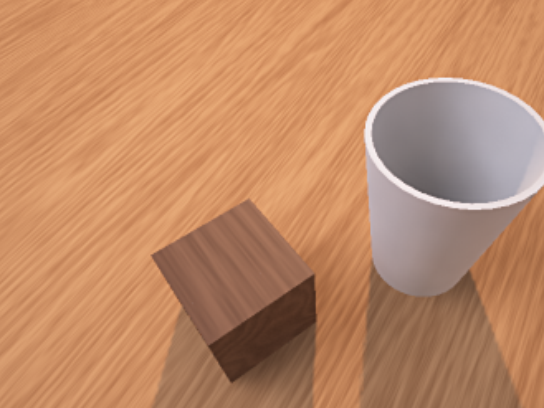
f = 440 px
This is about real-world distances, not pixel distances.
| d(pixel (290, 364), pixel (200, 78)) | 27cm |
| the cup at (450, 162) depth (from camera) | 25cm |
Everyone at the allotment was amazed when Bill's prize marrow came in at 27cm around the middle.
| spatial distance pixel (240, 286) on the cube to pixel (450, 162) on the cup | 14cm |
